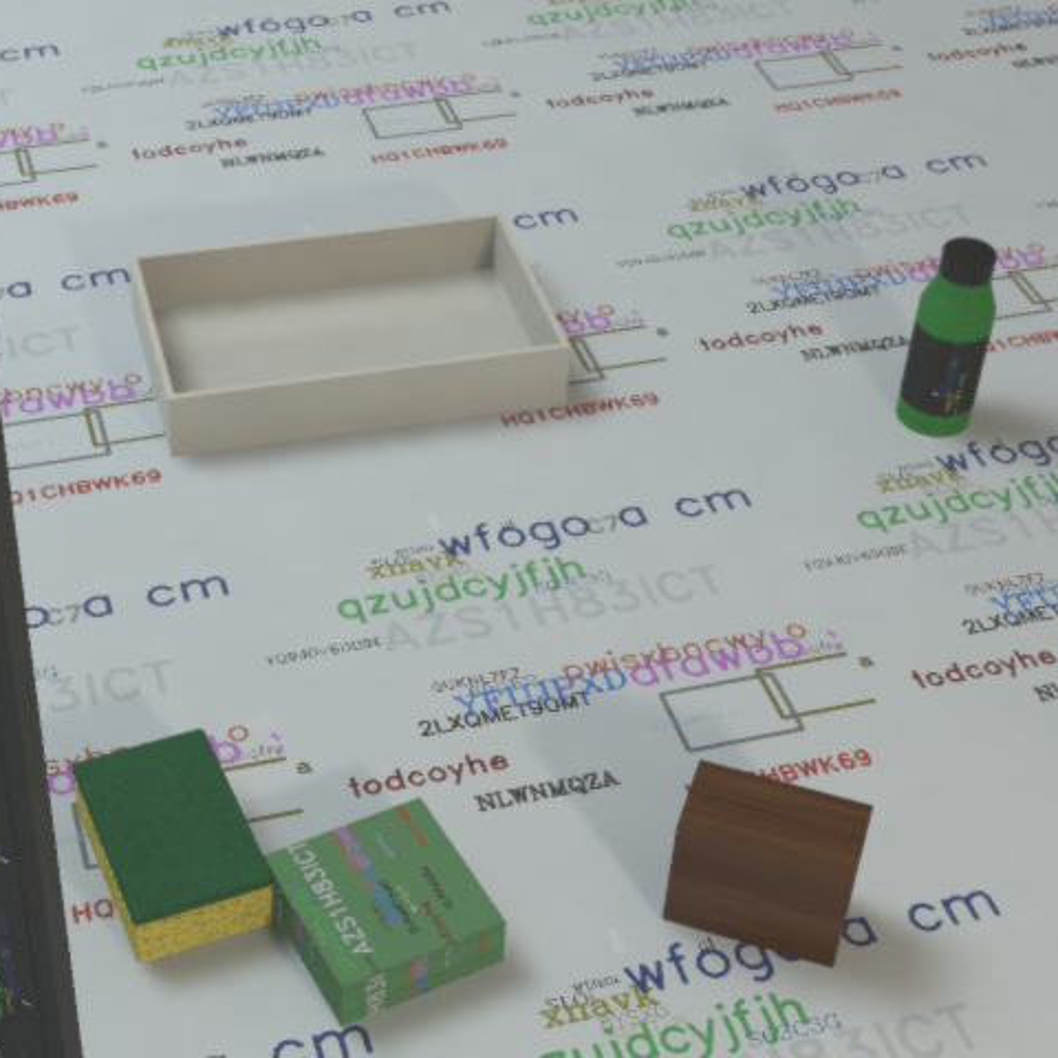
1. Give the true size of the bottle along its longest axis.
Somewhere around 12 centimetres.
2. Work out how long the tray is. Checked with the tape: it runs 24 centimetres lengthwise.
24 centimetres.
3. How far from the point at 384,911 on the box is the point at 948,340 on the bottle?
49.2 centimetres
